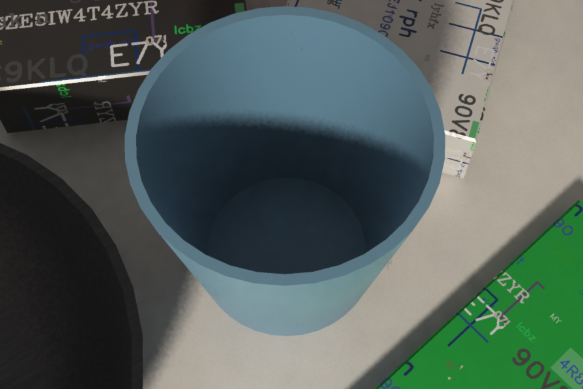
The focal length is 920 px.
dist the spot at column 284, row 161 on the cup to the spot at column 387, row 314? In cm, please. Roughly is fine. 6 cm
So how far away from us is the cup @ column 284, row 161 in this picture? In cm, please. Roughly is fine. 31 cm
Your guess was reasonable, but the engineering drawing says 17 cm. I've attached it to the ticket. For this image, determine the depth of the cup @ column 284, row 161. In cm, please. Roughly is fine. 17 cm
